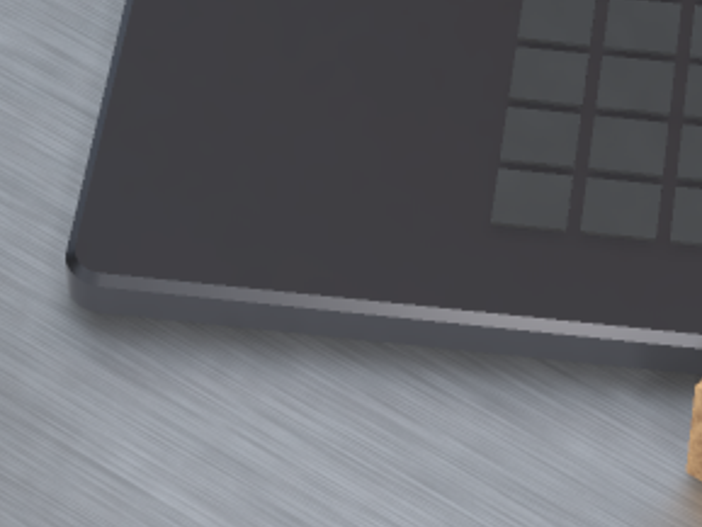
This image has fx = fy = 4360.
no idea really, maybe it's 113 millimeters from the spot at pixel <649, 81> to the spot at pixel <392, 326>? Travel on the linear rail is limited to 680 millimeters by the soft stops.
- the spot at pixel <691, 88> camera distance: 949 millimeters.
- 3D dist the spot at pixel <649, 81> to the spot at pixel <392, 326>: 89 millimeters.
